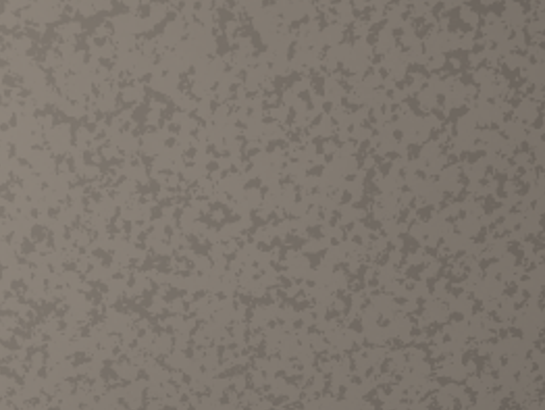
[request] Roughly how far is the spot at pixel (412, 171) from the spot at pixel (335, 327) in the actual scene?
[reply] 1.2 inches.
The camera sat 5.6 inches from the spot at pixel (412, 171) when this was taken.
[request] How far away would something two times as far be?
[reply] 11.2 inches.
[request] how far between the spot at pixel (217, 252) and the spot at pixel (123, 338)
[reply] 0.9 inches.
